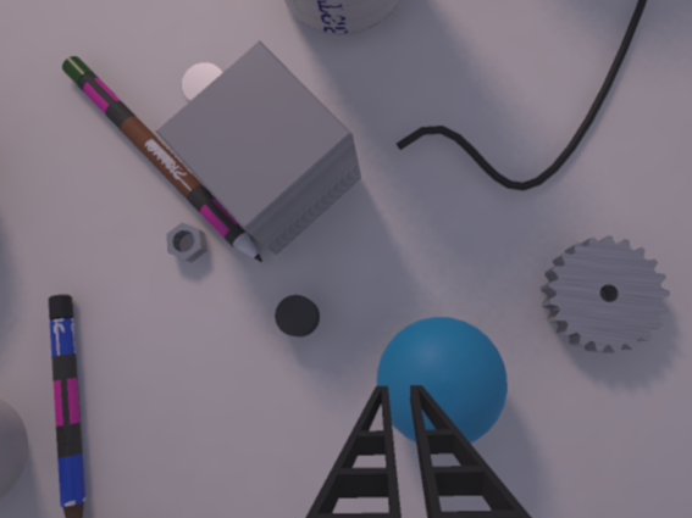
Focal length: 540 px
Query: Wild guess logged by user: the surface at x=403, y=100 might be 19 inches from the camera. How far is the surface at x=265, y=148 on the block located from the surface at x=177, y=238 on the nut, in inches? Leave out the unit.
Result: 3.1
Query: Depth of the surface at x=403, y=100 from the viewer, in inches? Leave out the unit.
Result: 10.6
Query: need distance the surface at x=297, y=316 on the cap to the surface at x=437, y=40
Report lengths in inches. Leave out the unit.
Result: 6.1
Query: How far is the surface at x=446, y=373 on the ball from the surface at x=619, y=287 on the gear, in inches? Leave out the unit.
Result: 3.7
